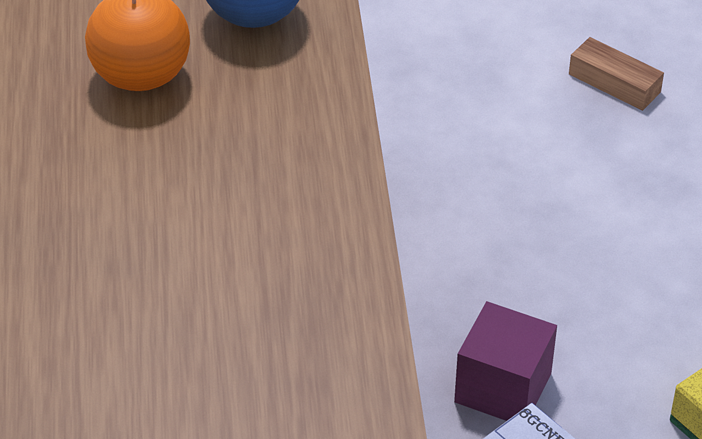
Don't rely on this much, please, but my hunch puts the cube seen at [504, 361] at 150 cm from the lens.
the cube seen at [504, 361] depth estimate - 124 cm
